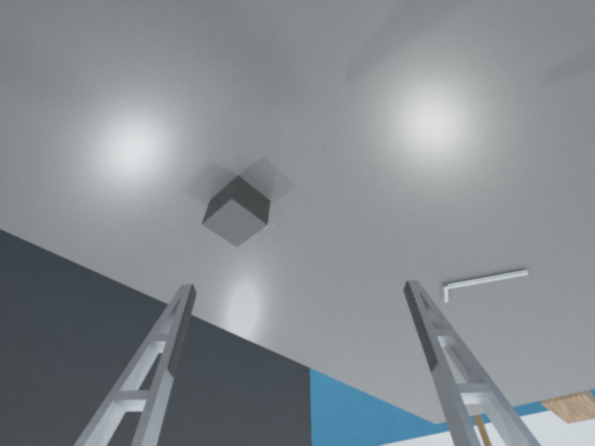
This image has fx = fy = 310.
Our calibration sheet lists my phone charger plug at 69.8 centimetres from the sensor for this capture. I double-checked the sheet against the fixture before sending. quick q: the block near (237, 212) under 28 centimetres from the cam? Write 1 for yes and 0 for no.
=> 1
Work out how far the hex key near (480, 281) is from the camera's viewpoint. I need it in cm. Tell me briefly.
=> Roughly 29 centimetres from the viewpoint.
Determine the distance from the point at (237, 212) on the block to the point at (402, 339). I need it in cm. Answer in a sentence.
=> It's about 28.4 centimetres.
